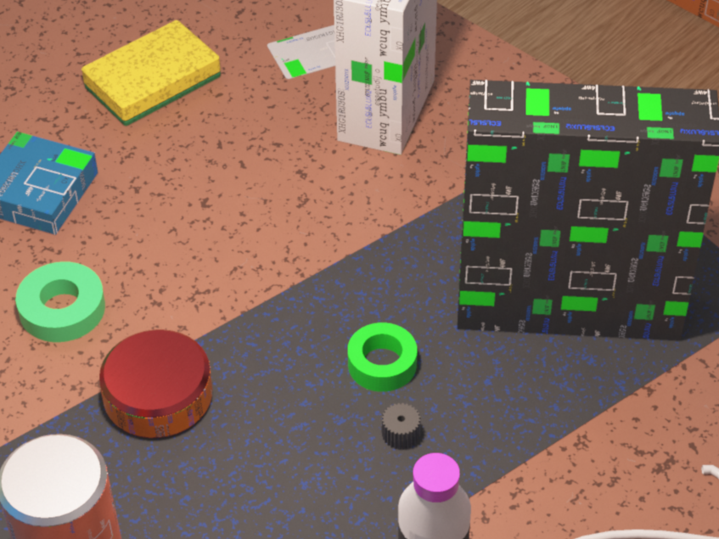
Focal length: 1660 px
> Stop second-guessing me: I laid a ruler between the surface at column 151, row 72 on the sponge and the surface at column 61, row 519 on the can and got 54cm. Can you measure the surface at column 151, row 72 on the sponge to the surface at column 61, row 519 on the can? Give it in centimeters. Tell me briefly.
You said it's 54cm.
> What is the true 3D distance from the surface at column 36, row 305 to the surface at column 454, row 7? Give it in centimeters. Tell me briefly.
I get 145.2cm.
